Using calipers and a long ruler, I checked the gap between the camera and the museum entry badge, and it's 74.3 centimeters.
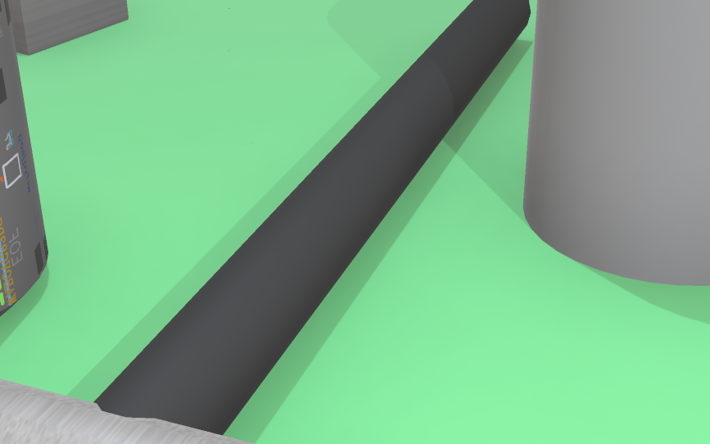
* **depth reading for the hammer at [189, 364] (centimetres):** 21.7
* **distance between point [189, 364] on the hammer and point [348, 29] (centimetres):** 29.4
